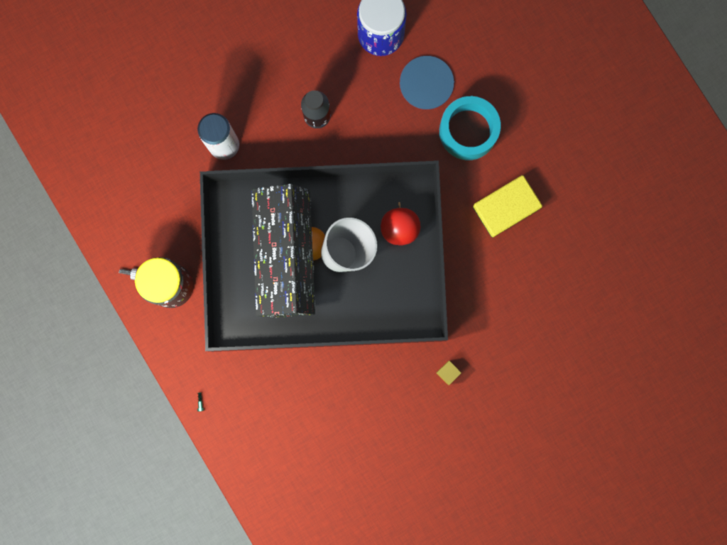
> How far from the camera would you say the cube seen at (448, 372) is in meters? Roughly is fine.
1.8m
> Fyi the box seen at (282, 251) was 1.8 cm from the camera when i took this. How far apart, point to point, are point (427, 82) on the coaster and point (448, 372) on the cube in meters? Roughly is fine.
0.5m
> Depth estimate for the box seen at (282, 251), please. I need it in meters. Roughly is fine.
It looks closer to 1.8m, so I'd double-check that 1.8 cm.
